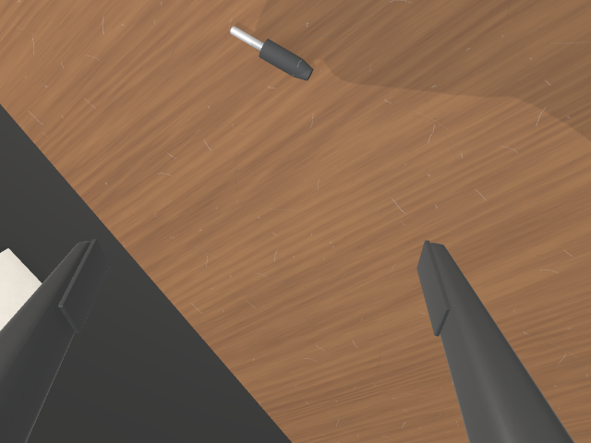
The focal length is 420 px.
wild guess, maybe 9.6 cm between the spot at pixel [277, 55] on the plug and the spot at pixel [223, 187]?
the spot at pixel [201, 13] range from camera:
20.7 cm
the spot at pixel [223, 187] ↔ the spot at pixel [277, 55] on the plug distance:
8.3 cm
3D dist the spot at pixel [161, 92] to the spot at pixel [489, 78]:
16.7 cm
